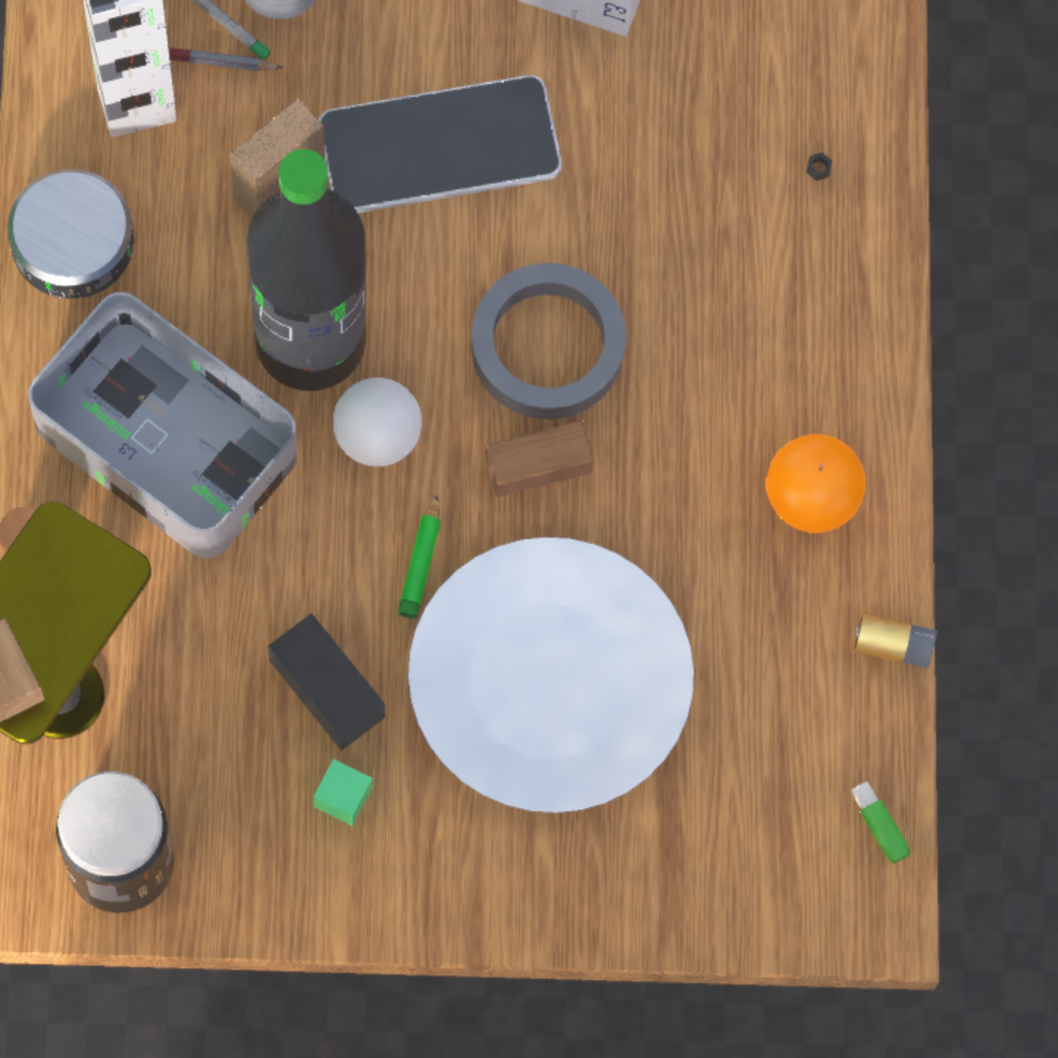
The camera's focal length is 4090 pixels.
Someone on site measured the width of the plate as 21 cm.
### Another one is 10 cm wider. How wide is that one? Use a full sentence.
Going by the figure you gave, it's 31 cm.

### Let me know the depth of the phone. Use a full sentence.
The distance from the camera to the phone is 319 cm.

